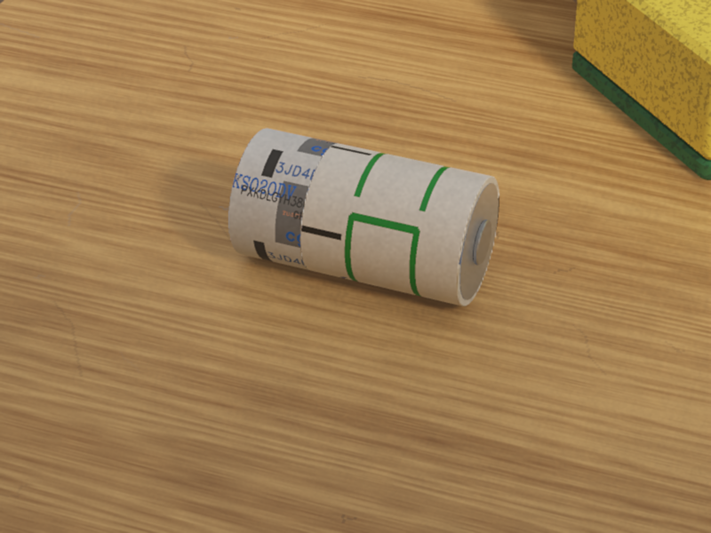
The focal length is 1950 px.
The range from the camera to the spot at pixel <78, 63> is 587 mm.
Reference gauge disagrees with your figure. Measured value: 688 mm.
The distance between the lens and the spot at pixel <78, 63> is 688 mm.
